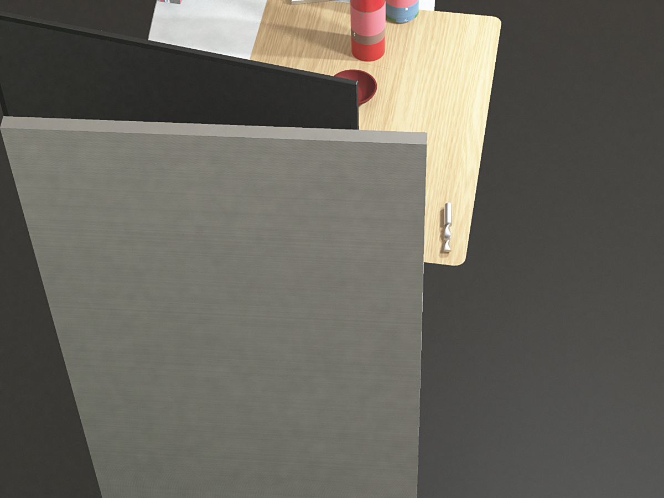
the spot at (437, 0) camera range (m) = 3.92
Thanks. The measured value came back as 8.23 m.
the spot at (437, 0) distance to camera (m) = 8.23
